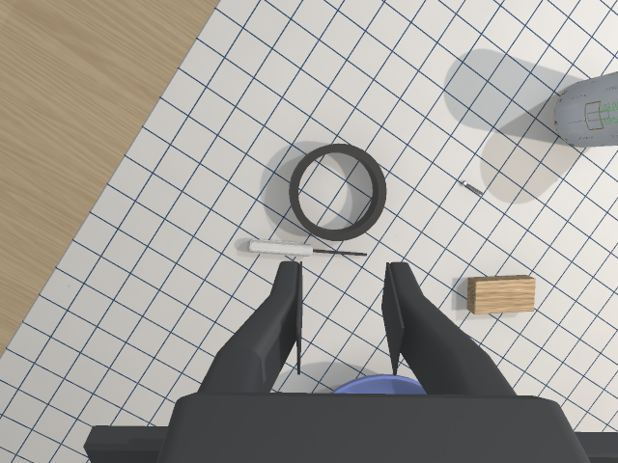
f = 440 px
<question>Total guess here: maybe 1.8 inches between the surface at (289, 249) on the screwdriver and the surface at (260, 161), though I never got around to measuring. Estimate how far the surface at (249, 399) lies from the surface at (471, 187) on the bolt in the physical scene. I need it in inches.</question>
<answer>I'd say 16.1 inches.</answer>
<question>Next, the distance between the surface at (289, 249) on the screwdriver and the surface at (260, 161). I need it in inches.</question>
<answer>My estimate is 3.5 inches.</answer>
